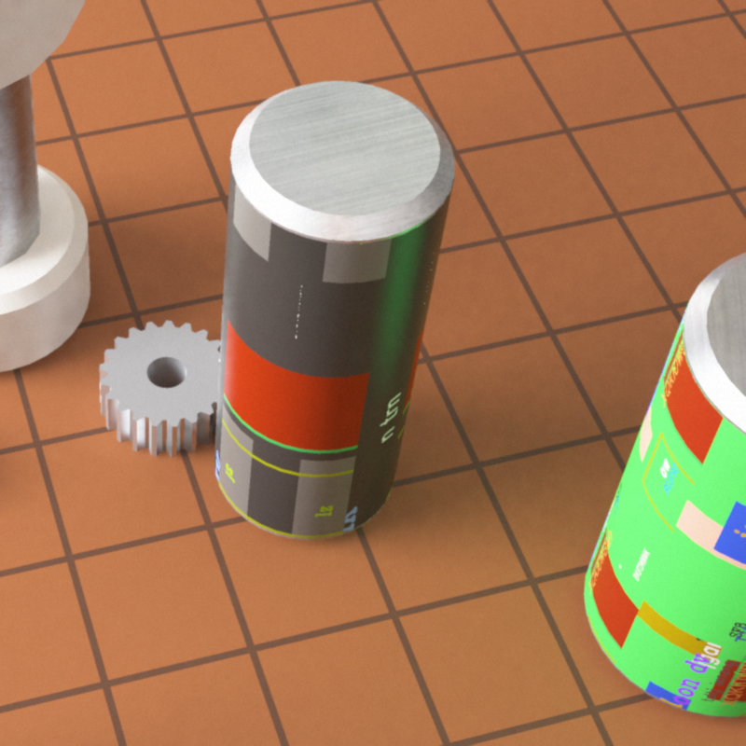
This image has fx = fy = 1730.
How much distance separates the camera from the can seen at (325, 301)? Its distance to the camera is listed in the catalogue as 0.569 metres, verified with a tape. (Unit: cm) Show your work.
Distance from the camera = 56.9 cm (your figure)
Answer: 56.9 cm
